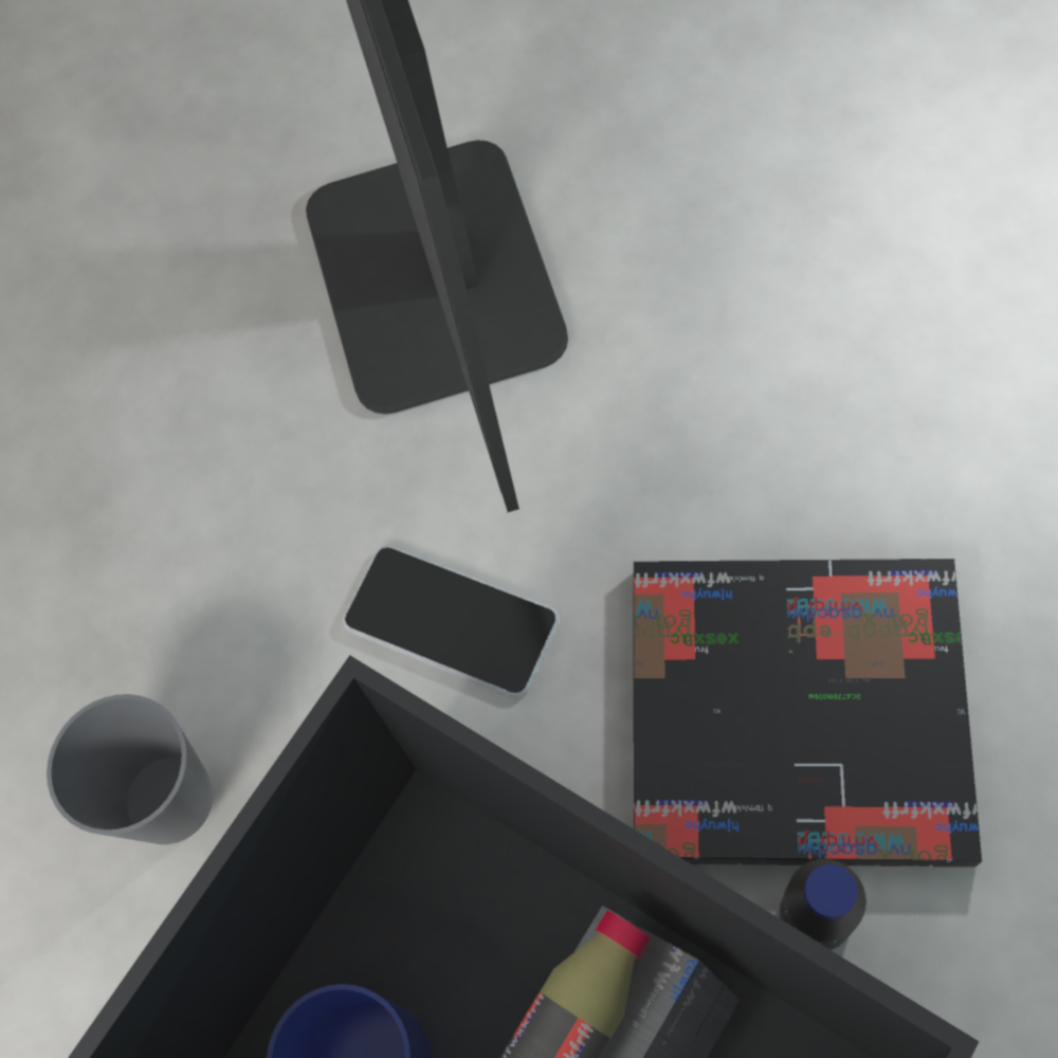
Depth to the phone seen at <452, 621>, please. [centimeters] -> 104.6 centimeters.
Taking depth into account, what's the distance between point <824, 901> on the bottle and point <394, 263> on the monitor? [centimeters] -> 59.7 centimeters.
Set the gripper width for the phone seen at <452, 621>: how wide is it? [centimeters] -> 7.1 centimeters.
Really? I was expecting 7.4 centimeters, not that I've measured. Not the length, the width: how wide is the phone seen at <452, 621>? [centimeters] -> 7.1 centimeters.
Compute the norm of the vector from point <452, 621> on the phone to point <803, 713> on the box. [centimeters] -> 25.3 centimeters.
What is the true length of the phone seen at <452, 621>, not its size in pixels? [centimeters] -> 14.5 centimeters.
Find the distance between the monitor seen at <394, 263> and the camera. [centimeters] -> 116.5 centimeters.
